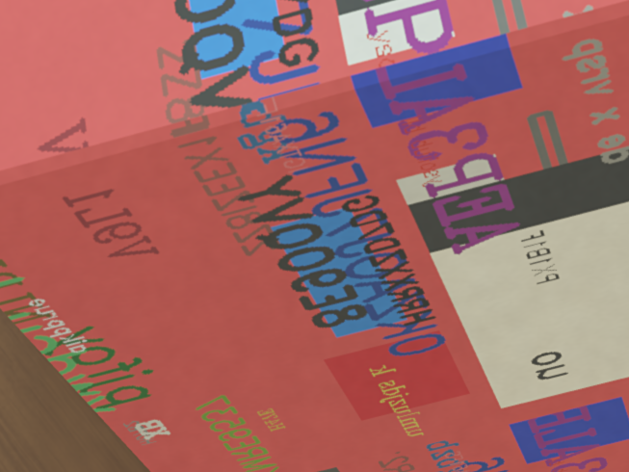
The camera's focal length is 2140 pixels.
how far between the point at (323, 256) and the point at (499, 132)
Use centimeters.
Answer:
Roughly 2.2 cm.
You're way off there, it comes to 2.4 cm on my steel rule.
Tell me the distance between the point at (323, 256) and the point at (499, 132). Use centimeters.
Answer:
2.4 cm
